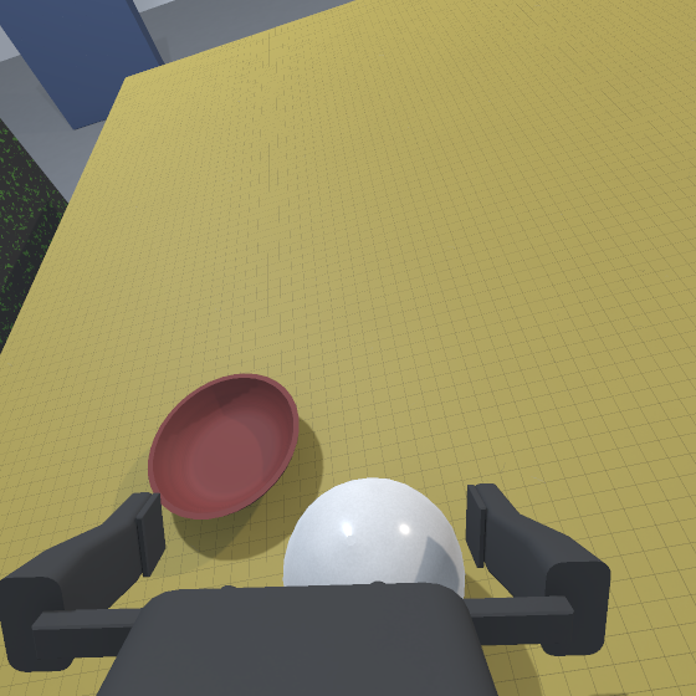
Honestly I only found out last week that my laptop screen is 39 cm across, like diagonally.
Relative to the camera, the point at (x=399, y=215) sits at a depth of 37 cm.
